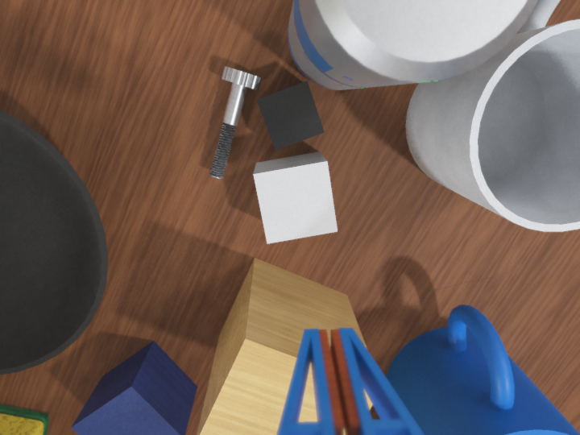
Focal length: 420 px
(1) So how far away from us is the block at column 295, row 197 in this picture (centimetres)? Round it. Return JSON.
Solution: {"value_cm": 20}
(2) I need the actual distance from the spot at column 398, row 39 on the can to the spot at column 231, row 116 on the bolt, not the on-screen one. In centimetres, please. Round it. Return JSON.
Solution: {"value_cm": 13}
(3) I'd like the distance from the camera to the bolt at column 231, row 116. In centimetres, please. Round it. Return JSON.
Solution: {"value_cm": 21}
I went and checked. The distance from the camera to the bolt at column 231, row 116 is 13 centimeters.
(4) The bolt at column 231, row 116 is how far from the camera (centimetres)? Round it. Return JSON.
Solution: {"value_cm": 13}
